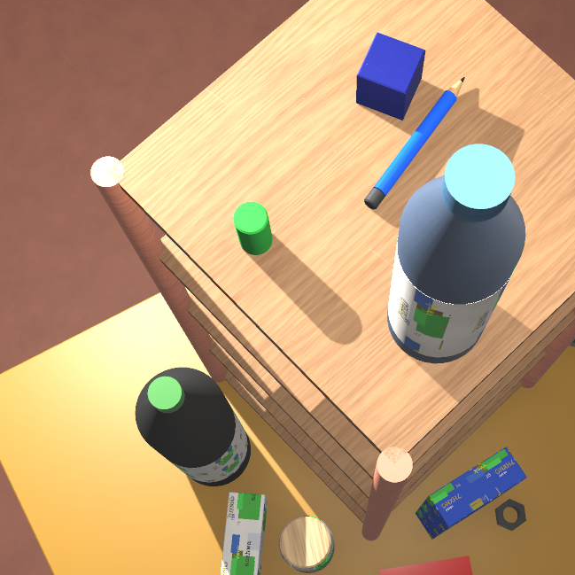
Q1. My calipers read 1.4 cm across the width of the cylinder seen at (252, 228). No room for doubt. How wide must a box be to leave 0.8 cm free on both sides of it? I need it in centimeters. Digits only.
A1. 3

